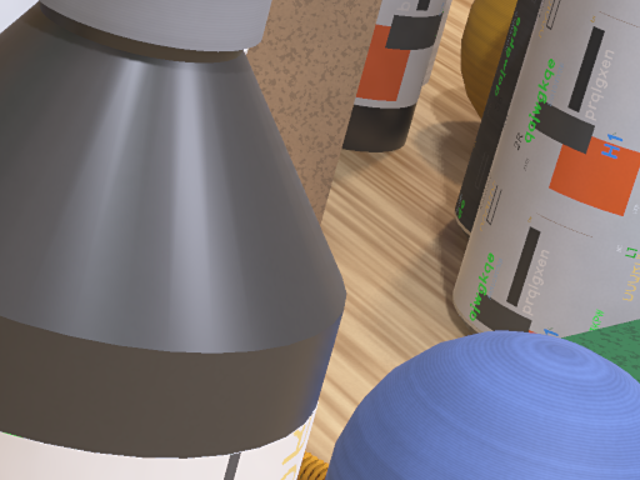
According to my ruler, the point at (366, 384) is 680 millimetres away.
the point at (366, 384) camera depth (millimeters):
680
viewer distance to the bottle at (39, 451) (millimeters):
334
